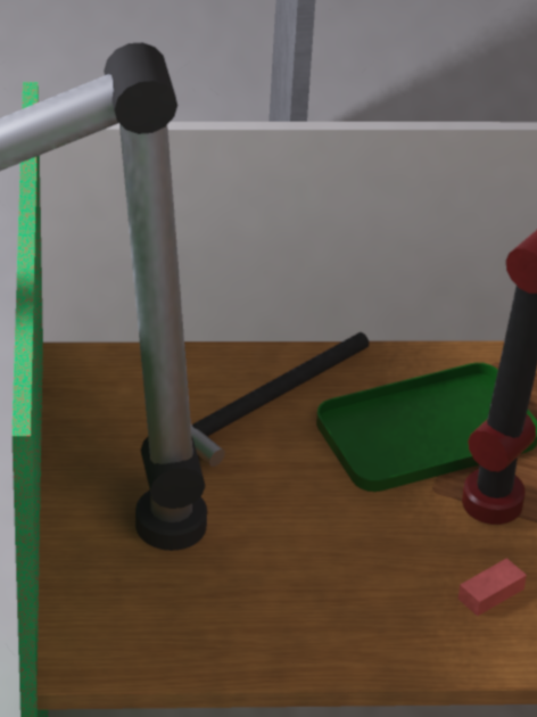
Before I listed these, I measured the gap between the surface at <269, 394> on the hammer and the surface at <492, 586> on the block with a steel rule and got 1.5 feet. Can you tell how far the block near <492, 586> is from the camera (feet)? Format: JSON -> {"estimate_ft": 10.1}
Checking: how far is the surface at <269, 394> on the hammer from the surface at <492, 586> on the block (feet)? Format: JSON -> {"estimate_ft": 1.5}
